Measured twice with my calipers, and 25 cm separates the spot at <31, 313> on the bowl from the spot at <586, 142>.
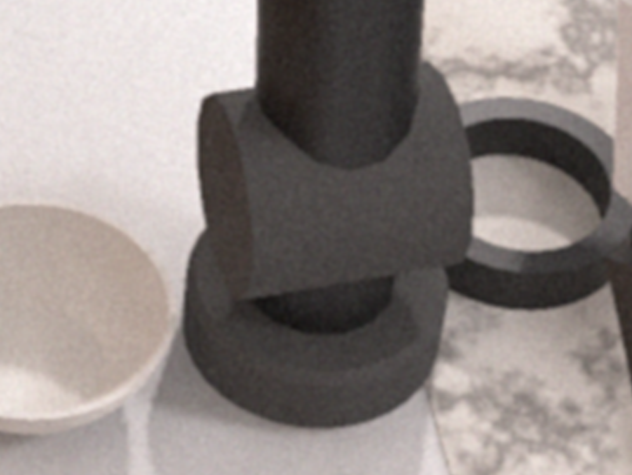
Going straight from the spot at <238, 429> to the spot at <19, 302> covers 11 cm.
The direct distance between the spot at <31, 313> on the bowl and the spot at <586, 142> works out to 25 cm.
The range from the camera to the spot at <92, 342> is 119 cm.
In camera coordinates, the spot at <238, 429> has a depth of 118 cm.
